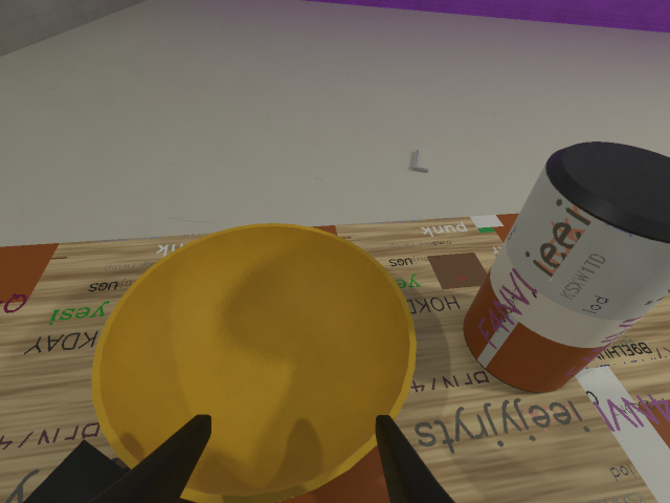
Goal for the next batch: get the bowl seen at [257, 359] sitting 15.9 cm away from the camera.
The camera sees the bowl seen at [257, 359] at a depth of 20.3 cm.
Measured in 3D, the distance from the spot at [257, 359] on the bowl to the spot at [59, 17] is 76.5 cm.
